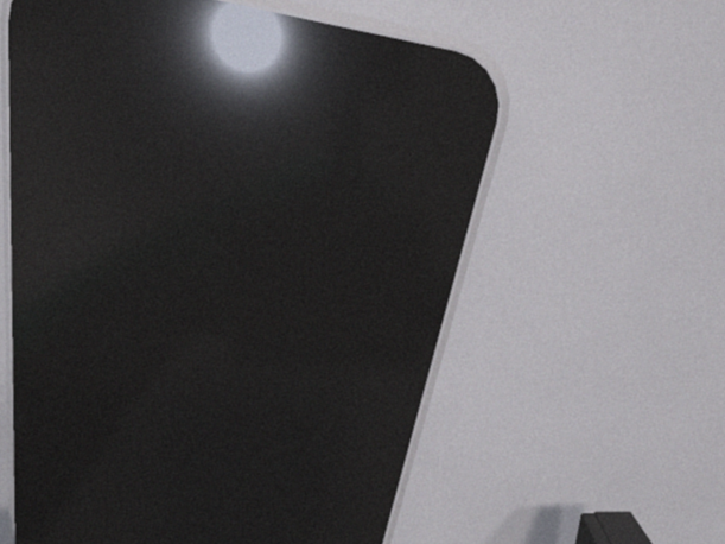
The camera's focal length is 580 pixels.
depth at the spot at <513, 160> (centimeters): 9.4
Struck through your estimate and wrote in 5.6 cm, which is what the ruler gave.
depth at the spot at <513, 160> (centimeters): 5.6
